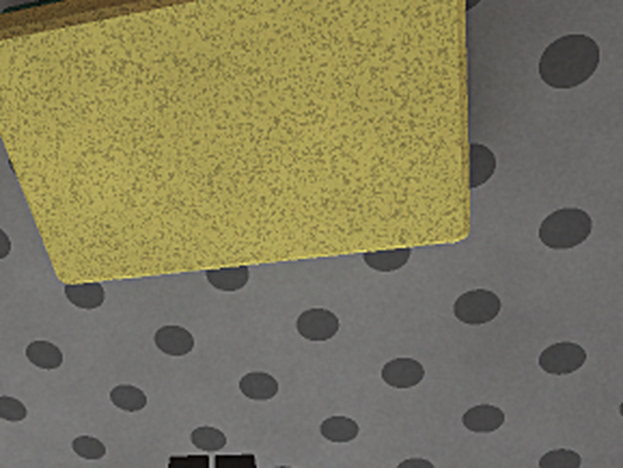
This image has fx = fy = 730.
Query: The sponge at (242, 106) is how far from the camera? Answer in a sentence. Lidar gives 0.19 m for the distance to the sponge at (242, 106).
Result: The z-distance from the camera to the sponge at (242, 106) is 0.19 m.
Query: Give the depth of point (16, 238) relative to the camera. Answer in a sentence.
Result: The camera sees point (16, 238) at a depth of 0.246 m.
